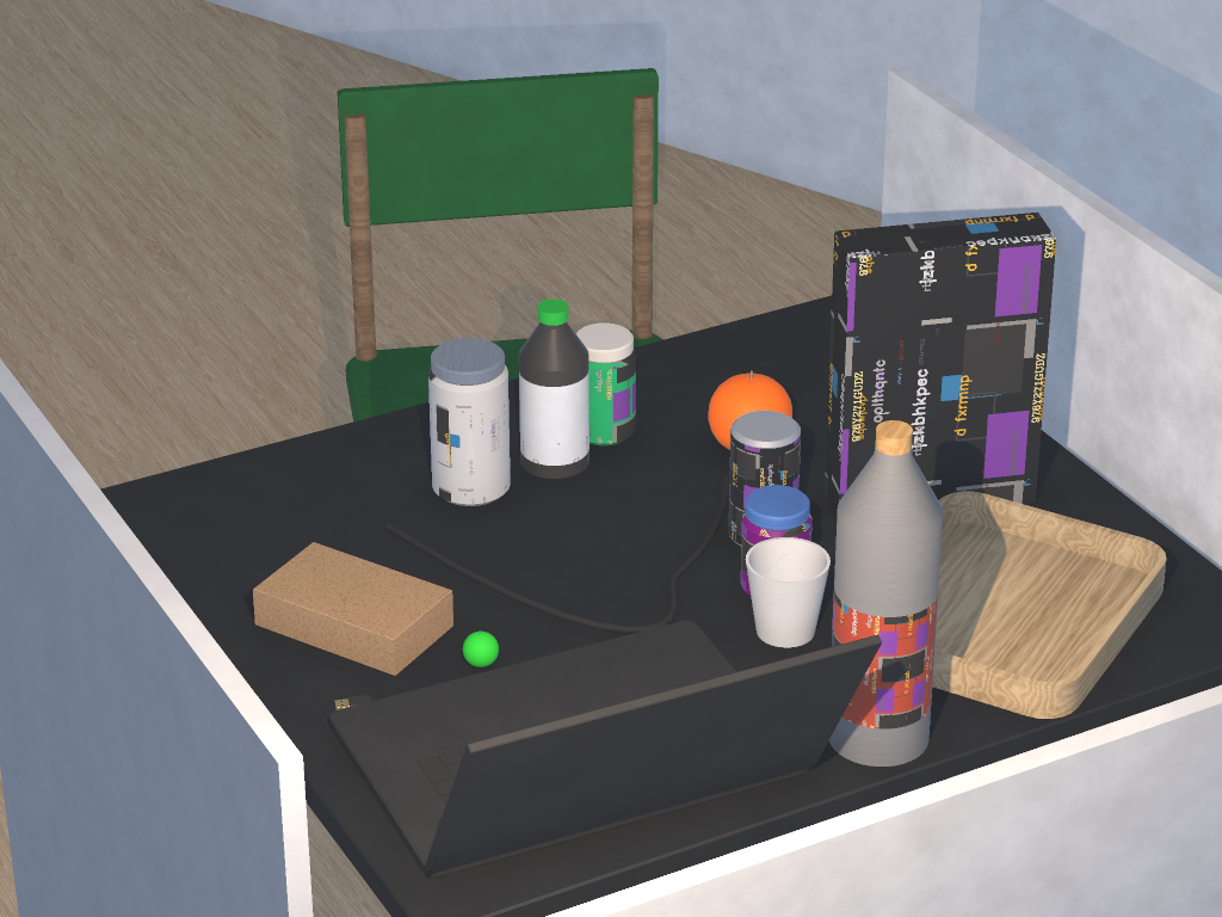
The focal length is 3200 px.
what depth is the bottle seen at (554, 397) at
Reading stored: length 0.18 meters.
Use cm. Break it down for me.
Physical span ≈ 18.0 cm (as stated)
Endpoints: (554, 299), (554, 478)
Apparent span = 478 − 299 = 179 px
Distance = focal length × physical span / apparent span = 3200 × 18.0 / 179 = 321.8 cm
